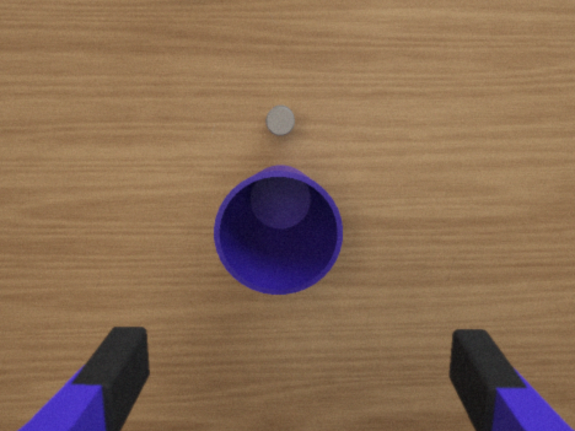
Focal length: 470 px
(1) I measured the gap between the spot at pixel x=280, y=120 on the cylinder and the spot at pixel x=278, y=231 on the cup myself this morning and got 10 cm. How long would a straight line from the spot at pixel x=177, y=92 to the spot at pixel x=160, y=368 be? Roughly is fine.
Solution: Straight line: 25 cm.
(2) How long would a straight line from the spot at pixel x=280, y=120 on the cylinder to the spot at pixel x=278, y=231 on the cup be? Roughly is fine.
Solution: From what you told me, 10 cm.
